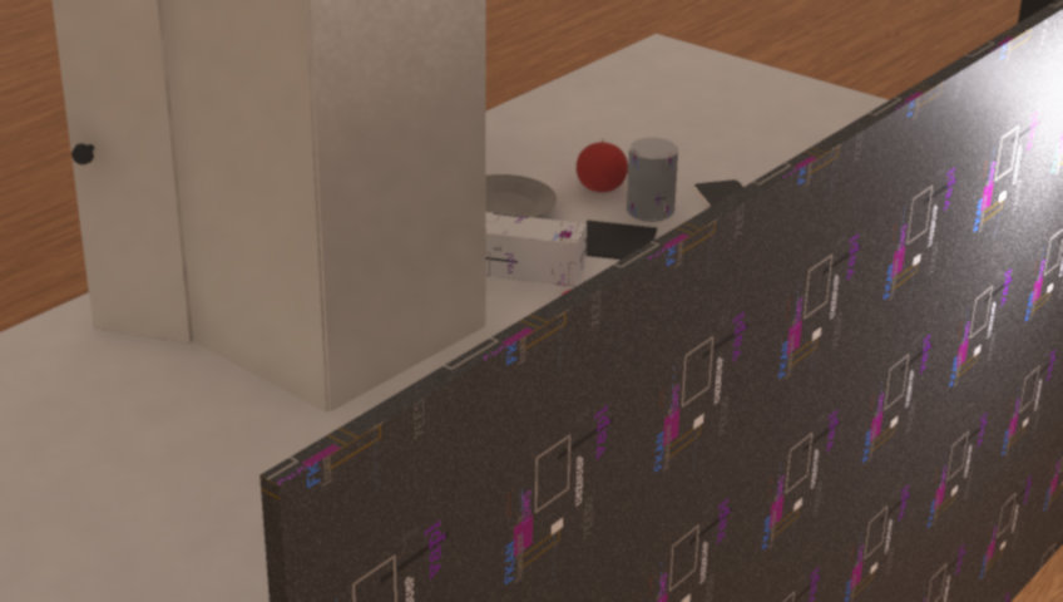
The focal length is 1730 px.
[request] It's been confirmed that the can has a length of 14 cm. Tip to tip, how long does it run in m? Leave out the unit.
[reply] 0.14
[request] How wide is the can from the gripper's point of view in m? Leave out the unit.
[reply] 0.08
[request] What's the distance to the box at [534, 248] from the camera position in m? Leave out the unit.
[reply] 2.72
